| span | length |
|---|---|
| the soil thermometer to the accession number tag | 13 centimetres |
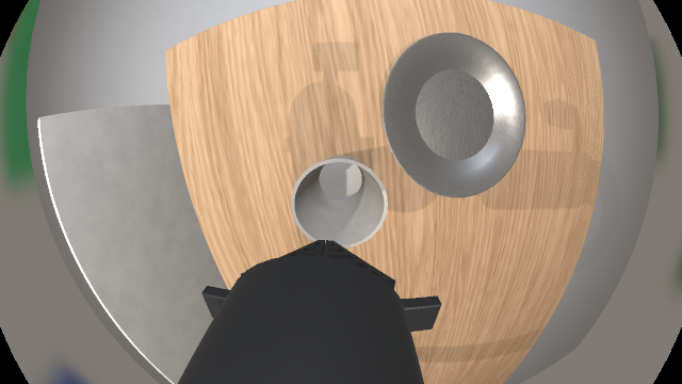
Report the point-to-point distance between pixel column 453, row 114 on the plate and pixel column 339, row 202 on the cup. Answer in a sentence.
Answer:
The segment joining pixel column 453, row 114 on the plate and pixel column 339, row 202 on the cup has a length of 17.1 centimetres.
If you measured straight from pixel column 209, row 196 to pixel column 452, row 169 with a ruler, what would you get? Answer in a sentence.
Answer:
The vector from pixel column 209, row 196 to pixel column 452, row 169 has a length of 31.6 centimetres.
